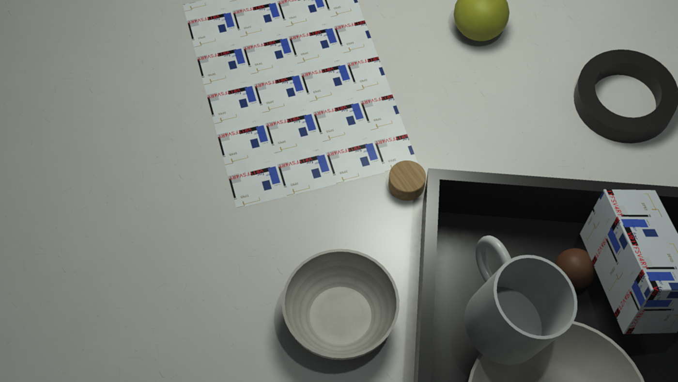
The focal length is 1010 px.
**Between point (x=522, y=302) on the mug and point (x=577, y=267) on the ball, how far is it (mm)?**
approximately 76 millimeters

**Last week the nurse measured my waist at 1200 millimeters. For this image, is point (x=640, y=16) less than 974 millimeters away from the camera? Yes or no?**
no

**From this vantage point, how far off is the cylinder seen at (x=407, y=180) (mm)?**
approximately 1101 millimeters

